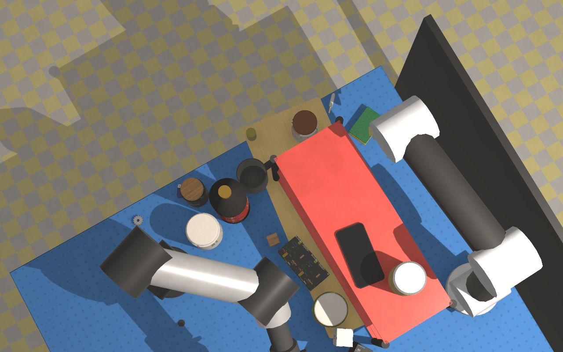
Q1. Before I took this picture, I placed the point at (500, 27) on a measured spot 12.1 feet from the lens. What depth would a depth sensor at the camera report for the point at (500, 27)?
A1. 12.1 feet

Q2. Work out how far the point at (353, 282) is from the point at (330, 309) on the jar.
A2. 0.7 feet

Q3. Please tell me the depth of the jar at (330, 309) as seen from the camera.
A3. 8.7 feet

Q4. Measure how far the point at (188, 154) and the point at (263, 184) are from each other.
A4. 3 feet

